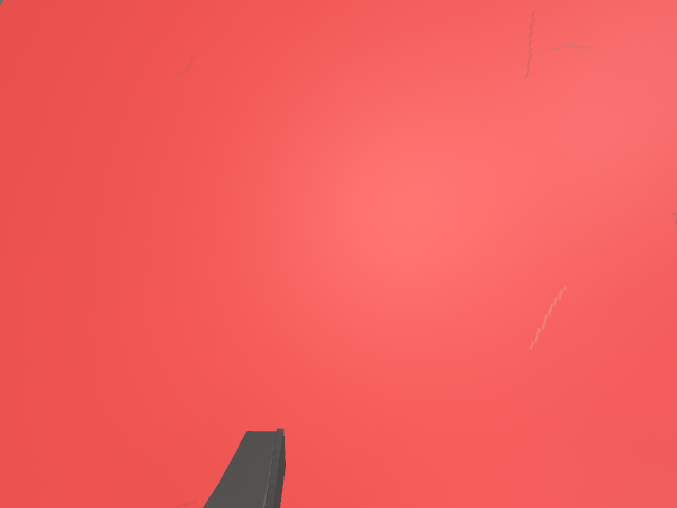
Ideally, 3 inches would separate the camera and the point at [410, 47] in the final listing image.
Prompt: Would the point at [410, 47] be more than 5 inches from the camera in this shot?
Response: Yes

